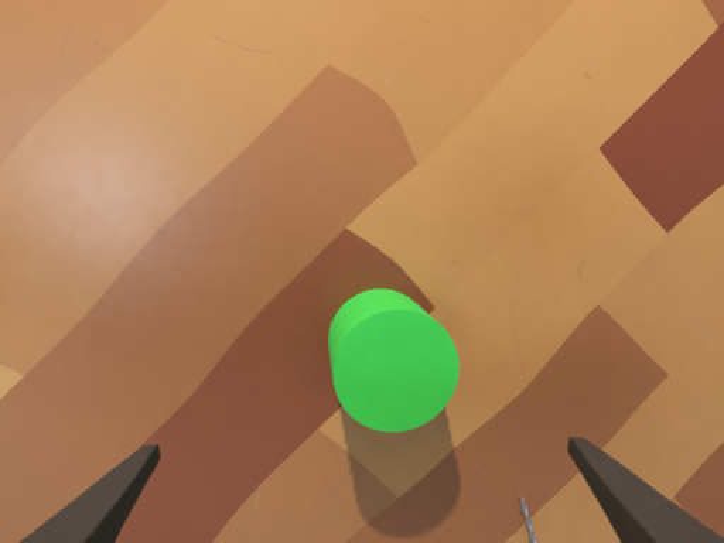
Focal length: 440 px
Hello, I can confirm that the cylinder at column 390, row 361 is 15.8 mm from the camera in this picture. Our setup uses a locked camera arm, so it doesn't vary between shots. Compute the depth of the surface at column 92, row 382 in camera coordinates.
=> 18.6 centimetres
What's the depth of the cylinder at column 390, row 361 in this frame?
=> I think there's been a mix-up: it looks like 15.8 centimetres, not 15.8 mm.
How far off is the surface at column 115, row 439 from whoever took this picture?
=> 19 centimetres
